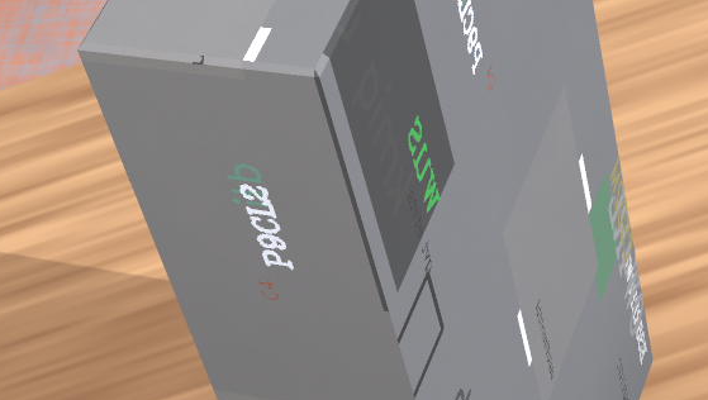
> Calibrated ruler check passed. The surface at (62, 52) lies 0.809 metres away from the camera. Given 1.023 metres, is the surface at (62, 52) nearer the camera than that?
yes
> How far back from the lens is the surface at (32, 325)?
0.383 metres
